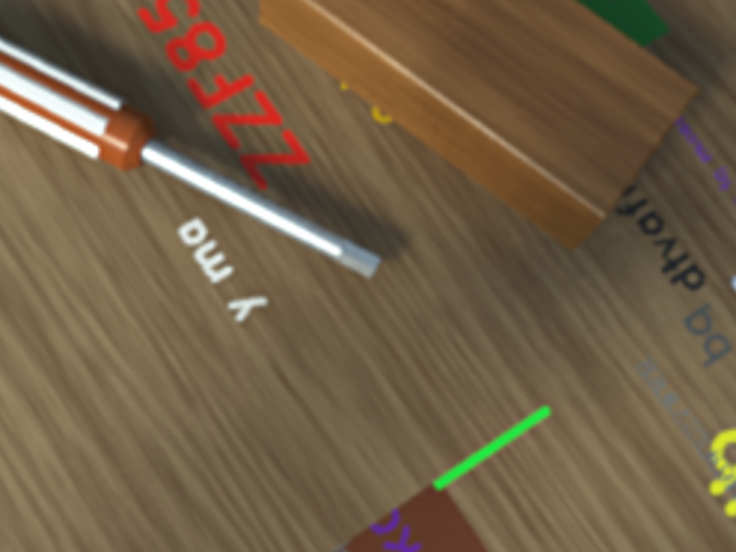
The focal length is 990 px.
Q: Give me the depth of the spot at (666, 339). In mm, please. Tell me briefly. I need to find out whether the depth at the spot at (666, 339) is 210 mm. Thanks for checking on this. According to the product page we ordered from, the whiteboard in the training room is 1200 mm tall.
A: The distance between the lens and the spot at (666, 339) is 266 mm.
